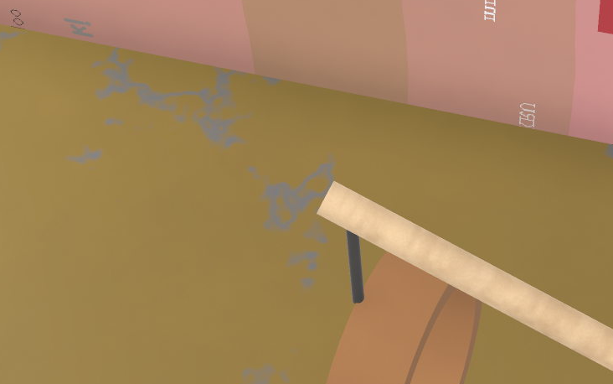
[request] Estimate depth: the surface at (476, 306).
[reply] 64 cm.
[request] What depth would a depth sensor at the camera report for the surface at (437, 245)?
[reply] 54 cm.
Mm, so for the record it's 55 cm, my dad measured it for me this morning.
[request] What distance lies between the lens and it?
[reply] 55 cm.
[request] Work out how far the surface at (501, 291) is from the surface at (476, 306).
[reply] 10 cm.
